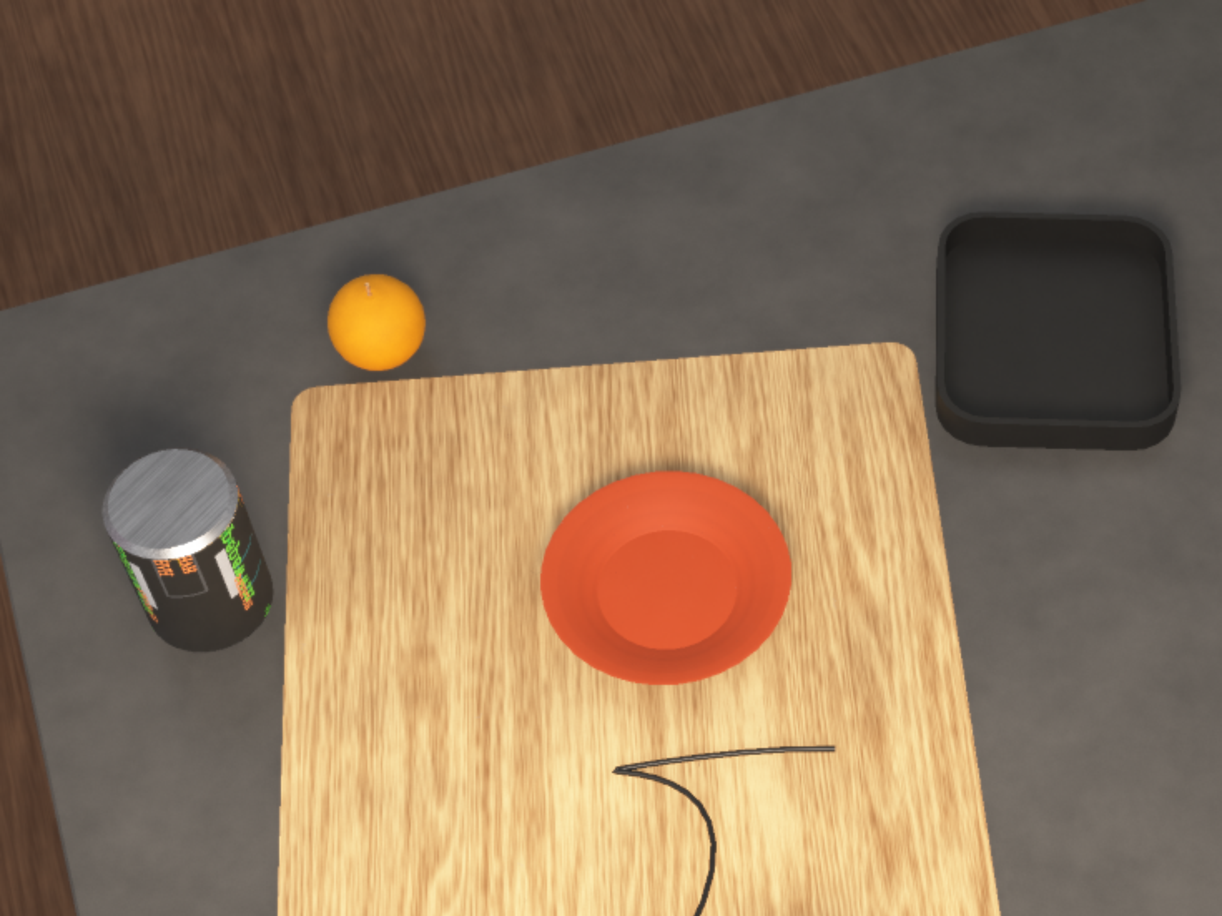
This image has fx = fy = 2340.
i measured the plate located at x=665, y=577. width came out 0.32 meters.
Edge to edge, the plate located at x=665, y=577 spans 0.32 meters.
